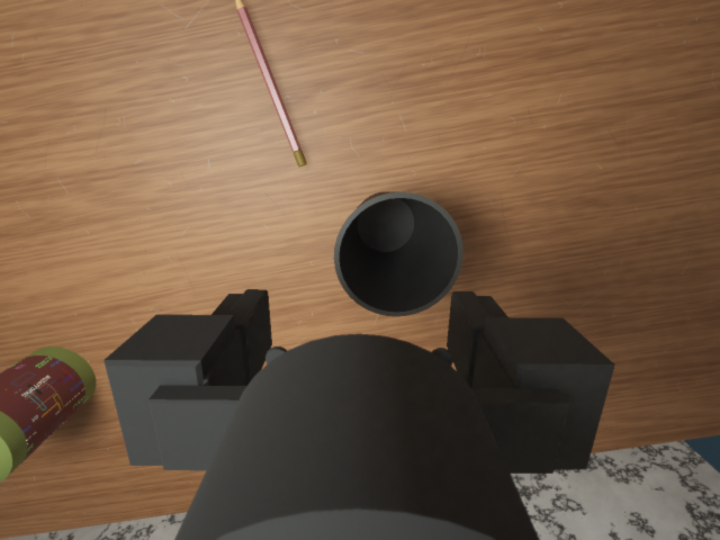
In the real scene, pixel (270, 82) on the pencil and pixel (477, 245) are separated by 20.2 cm, point to point.
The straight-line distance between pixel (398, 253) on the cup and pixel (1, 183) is 31.4 cm.
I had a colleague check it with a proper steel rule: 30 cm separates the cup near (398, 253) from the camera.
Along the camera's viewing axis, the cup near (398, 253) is 30 cm out.
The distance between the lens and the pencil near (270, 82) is 26.6 cm.
